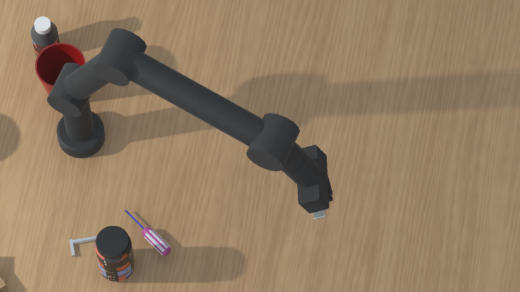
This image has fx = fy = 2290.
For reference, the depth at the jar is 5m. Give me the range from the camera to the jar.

5m.

